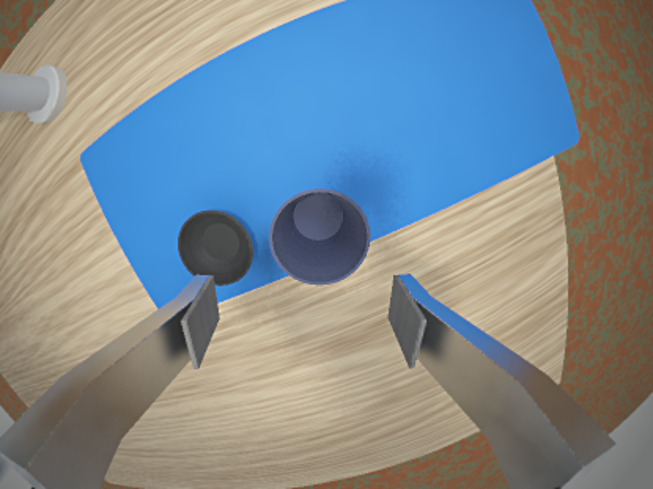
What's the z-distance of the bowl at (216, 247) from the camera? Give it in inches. approximately 13.6 inches
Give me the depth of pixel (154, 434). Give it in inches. approximately 19.3 inches
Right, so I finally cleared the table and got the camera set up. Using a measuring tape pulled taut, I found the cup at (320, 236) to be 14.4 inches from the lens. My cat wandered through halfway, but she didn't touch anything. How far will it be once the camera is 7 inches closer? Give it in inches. 7.4 inches
